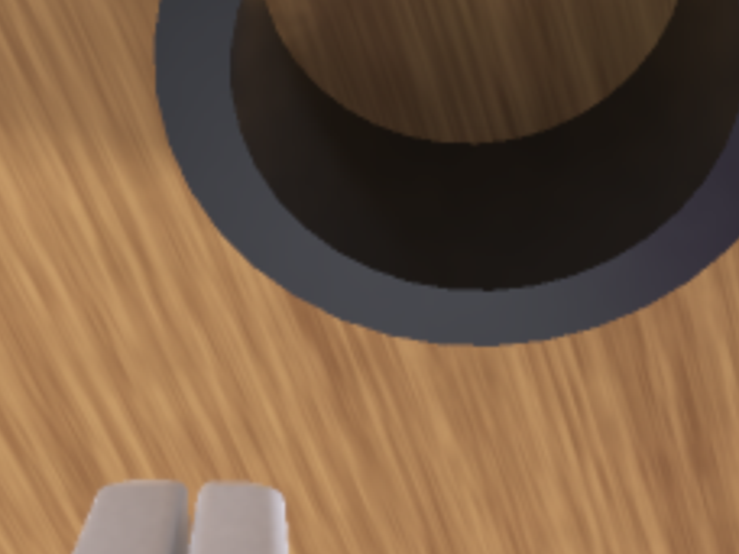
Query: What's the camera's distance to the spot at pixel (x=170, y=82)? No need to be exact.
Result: Roughly 21 centimetres.
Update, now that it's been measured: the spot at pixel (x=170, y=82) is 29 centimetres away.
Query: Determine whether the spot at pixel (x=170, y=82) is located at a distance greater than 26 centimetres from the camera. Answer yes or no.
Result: Yes.
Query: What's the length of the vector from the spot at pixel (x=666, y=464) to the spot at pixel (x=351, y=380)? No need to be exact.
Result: Roughly 10 centimetres.
